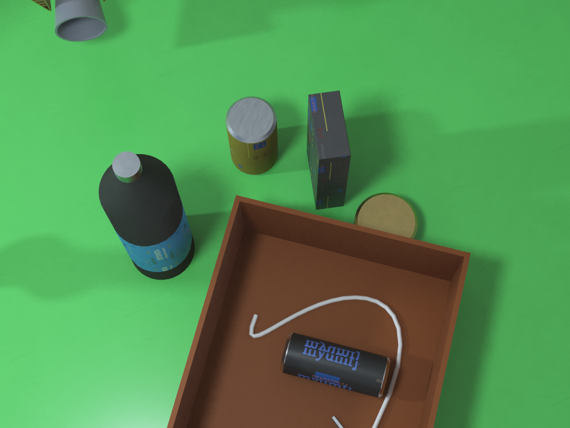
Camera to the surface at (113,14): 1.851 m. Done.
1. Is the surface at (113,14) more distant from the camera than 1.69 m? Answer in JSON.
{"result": true}
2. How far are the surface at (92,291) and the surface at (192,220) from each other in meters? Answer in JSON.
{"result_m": 0.206}
